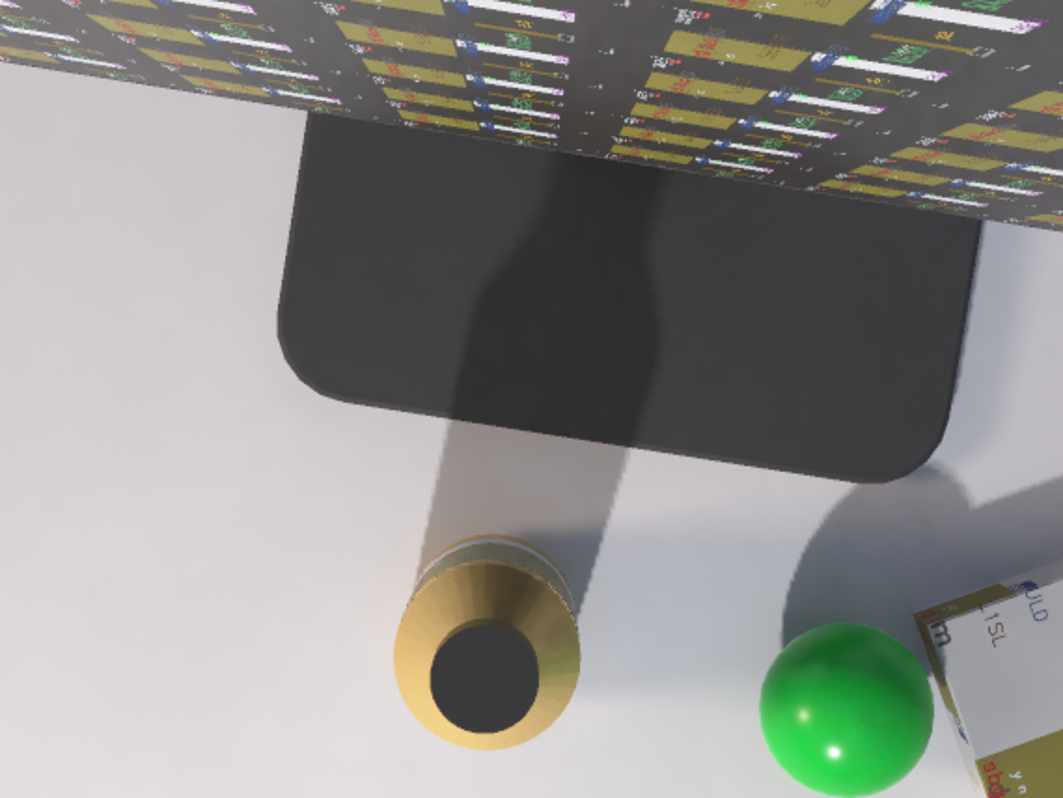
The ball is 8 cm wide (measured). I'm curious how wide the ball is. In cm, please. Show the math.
Real size = 8.0 cm, as given
So the width is 8.0 cm.
